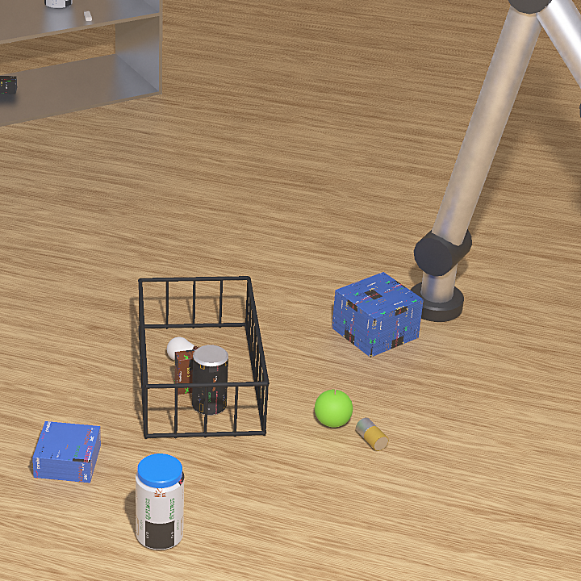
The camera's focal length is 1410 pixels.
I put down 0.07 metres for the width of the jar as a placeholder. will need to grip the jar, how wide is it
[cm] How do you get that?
Depth ≈ 230.1 cm
Opposite edges: (135, 501), (183, 501)
Size in pixels = 183 − 135 = 48 px
Physical size = depth × size in pixels ÷ focal length = 230.1 × 48 ÷ 1410 = 7.8 cm
